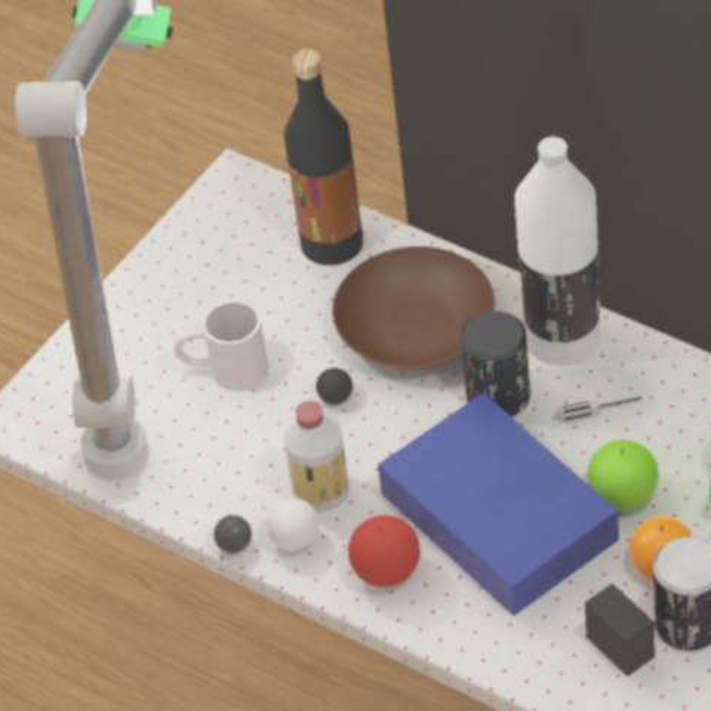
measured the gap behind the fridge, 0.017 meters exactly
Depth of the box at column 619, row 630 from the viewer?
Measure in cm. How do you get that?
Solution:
Actual span ≈ 9.4 cm
Edge pixels: (589, 598), (651, 660)
Span in the image = sqrt((651 - 589)^2 + (660 - 598)^2) = 88 px
Focal length ≈ 2980 px
Depth = focal length * actual span / span in the image = 2980 * 9.4 / 88 = 318.3 cm
